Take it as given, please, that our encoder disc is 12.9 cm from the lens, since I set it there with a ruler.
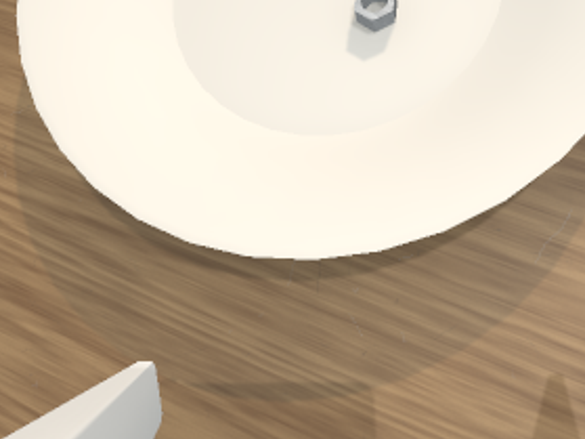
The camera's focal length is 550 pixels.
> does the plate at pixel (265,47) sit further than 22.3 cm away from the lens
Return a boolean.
False
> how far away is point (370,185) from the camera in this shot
Around 15.9 cm
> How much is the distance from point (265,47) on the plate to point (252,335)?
Around 9.6 cm
